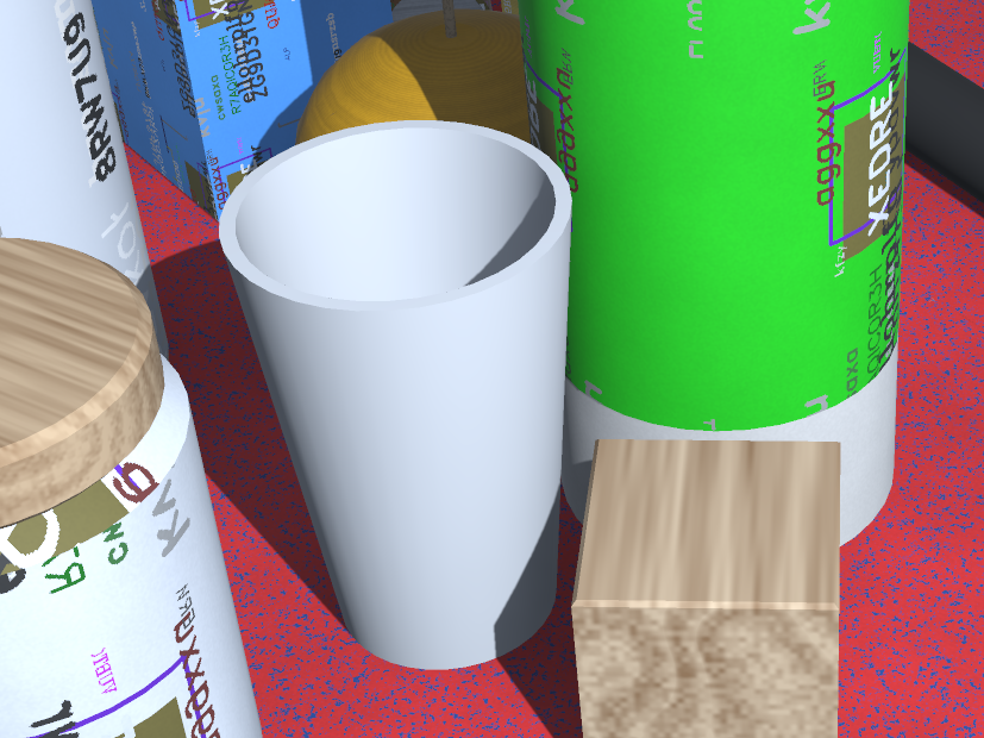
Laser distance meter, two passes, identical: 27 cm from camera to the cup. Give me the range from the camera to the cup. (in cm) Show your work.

Distance = 27.0 cm (your figure)
Answer: 27.0 cm
